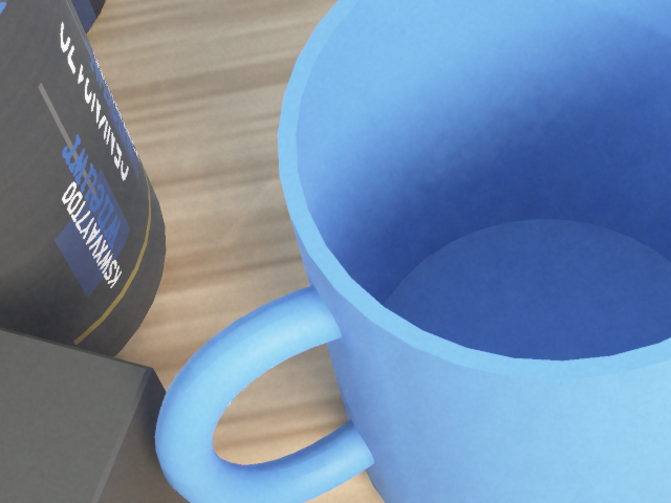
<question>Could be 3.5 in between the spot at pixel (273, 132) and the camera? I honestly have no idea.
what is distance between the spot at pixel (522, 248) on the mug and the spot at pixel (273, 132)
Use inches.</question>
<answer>The 3D distance between the spot at pixel (522, 248) on the mug and the spot at pixel (273, 132) comes to 2.8 in.</answer>
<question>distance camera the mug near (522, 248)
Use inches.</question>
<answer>The camera is separated from the mug near (522, 248) by 13.6 in.</answer>
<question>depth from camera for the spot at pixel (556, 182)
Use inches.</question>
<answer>The spot at pixel (556, 182) is at a depth of 13.1 in.</answer>
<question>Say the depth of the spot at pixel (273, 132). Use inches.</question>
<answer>The spot at pixel (273, 132) has a depth from the camera of 14.7 in.</answer>
